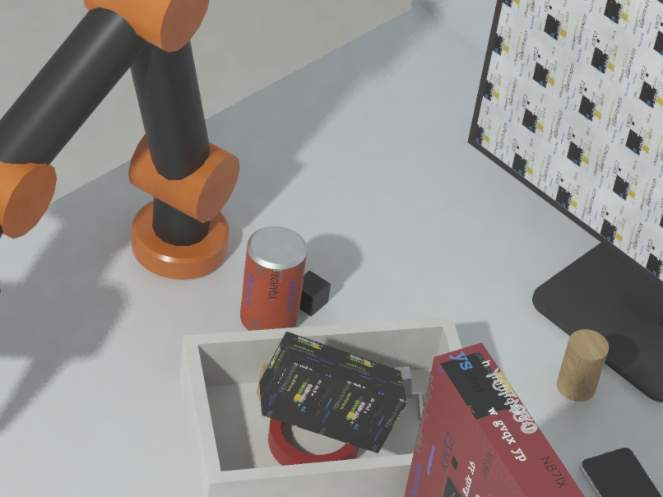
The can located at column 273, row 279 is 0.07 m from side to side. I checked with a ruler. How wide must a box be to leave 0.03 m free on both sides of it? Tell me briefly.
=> It works out to 0.13 m.
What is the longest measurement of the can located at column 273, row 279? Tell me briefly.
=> 0.13 m.
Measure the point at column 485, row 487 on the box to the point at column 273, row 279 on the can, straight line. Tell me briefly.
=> Straight line: 0.47 m.
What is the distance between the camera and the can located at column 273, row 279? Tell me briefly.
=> That's 2.27 m.
